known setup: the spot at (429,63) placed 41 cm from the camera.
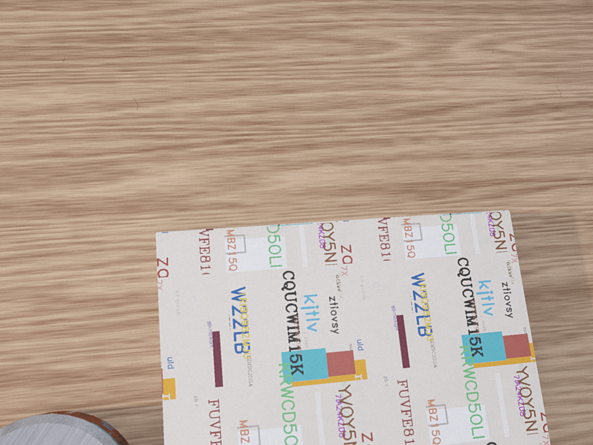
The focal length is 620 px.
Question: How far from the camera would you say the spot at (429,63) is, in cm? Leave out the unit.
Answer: 41

